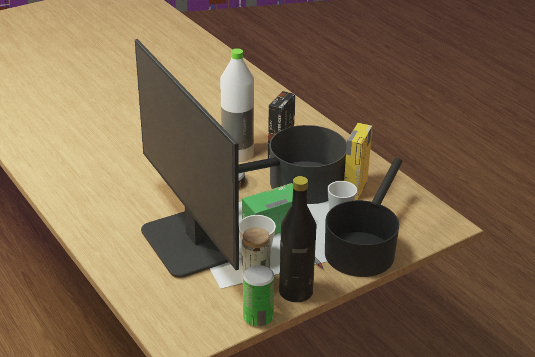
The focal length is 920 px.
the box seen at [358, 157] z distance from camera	7 ft
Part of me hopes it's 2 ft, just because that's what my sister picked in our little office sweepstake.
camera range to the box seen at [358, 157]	7 ft
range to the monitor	7 ft
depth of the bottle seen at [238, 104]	8 ft
